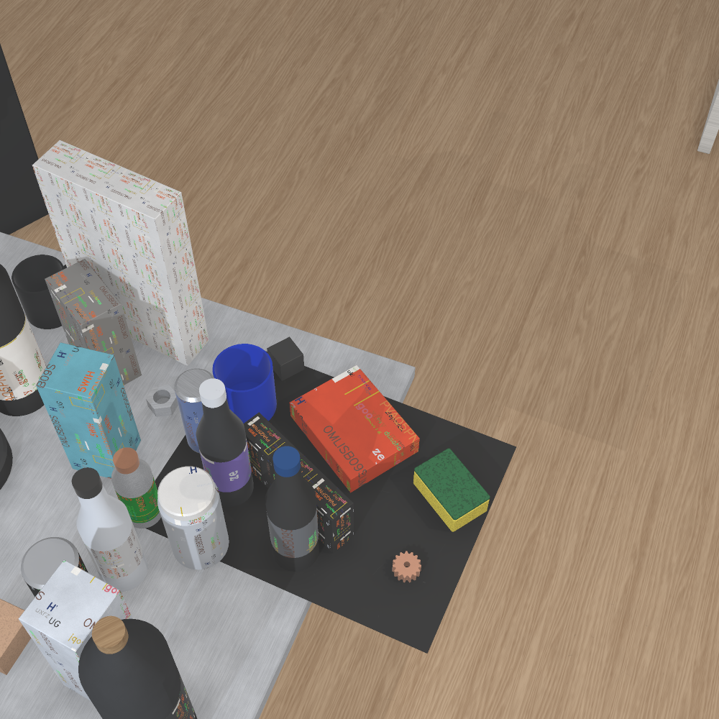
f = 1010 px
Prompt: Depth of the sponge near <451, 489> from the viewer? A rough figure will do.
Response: 1.32 m

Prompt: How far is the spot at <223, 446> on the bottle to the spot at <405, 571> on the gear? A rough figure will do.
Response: 0.28 m

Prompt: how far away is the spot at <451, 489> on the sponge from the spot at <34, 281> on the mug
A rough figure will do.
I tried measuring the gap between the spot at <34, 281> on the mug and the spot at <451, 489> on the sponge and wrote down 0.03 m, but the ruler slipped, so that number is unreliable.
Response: 0.71 m

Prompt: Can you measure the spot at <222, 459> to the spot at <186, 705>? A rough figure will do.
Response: 0.3 m

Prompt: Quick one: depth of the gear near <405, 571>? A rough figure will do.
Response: 1.27 m

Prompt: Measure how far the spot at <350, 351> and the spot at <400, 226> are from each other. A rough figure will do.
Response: 1.1 m

